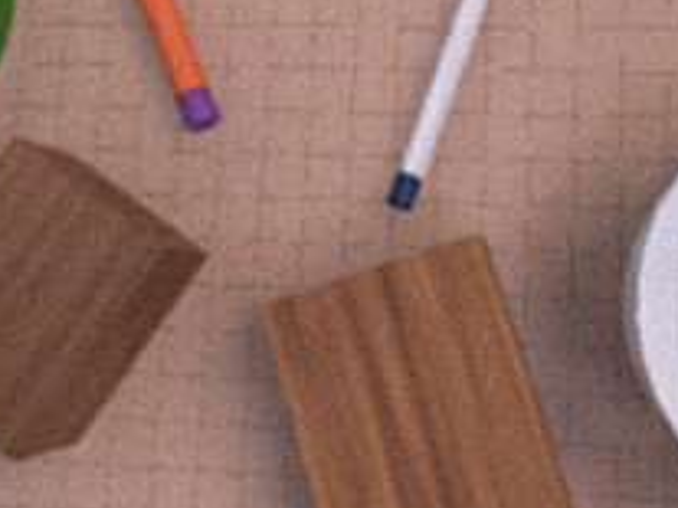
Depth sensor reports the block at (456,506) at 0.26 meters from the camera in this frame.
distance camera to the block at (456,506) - 0.26 meters
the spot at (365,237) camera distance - 0.301 meters
